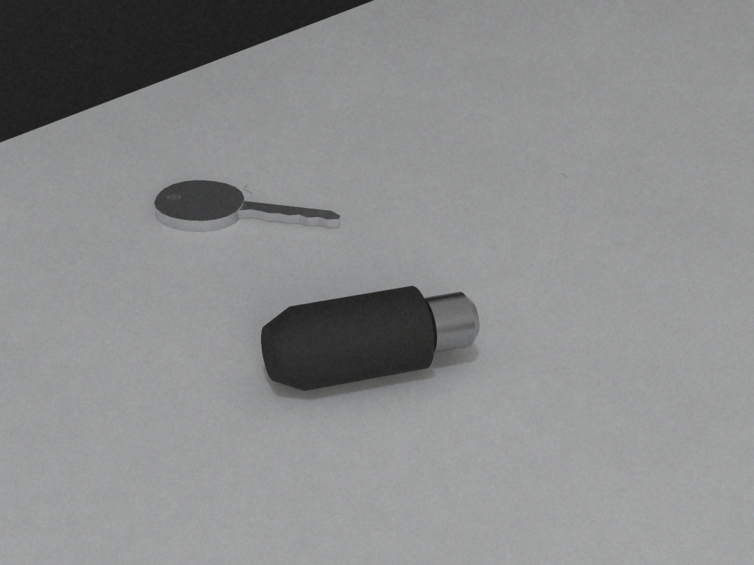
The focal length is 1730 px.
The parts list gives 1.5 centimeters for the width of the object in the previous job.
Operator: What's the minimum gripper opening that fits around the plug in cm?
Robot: For the plug, the width is 2 centimeters.
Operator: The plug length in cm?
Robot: The span of the plug along its longest direction is 5.3 centimeters.
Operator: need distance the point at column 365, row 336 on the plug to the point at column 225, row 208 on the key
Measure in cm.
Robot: A string stretched from the point at column 365, row 336 on the plug to the point at column 225, row 208 on the key would measure 9.7 centimeters.
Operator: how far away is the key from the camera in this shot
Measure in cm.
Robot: Along the camera's viewing axis, the key is 48.8 centimeters out.
